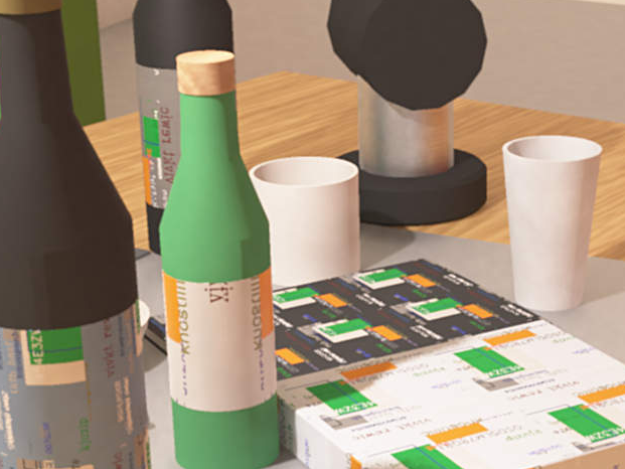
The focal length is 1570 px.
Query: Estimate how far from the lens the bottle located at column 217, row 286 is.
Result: 84.3 centimeters
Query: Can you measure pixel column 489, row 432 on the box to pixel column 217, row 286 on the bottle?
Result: 16.8 centimeters
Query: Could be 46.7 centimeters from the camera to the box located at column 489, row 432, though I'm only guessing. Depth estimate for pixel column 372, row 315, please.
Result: 107.7 centimeters
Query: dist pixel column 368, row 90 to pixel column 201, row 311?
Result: 49 centimeters
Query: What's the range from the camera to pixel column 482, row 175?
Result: 131.9 centimeters
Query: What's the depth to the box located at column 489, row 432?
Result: 85.2 centimeters
